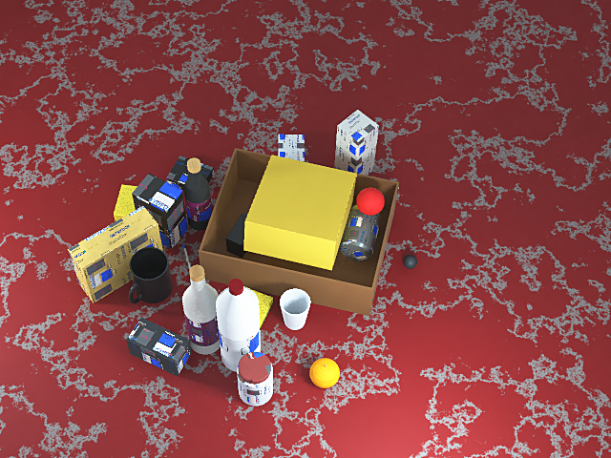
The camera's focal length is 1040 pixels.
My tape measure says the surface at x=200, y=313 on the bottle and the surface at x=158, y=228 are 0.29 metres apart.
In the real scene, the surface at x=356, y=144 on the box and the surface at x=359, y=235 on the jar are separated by 0.23 metres, point to point.
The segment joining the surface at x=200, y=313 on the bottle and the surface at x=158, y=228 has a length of 0.29 metres.
